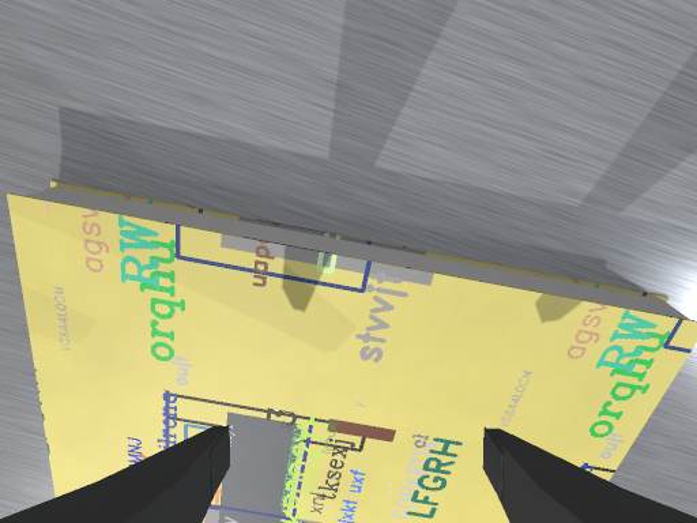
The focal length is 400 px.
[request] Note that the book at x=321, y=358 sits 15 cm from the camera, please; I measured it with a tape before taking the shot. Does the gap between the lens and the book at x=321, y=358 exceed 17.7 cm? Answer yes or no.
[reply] No
